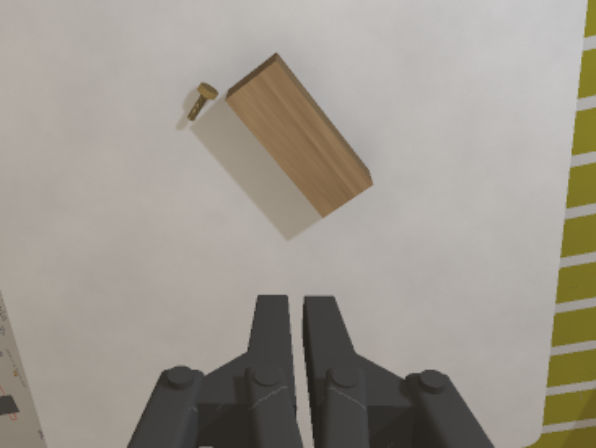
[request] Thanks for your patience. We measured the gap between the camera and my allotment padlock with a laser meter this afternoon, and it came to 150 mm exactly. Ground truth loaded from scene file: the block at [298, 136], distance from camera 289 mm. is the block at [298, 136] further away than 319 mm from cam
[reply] No.
